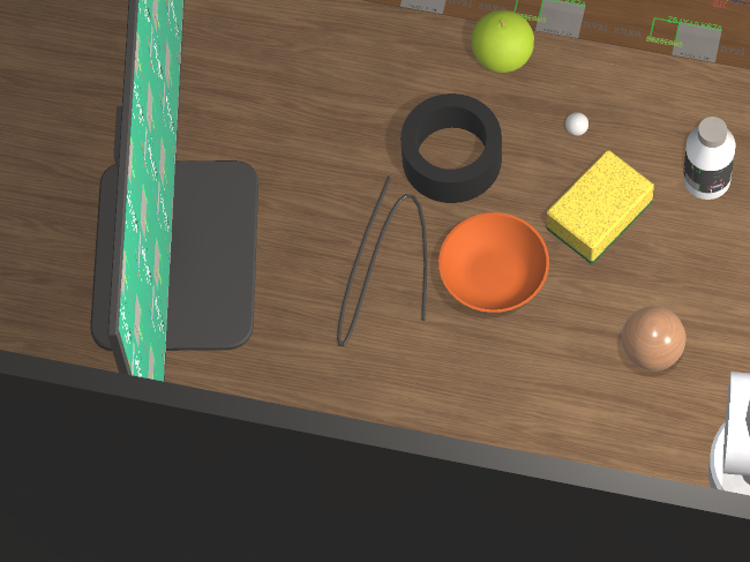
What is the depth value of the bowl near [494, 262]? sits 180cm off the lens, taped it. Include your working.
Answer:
Depth = 180.0 cm, as given
There's nothing to calculate: the depth is 180.0 cm.
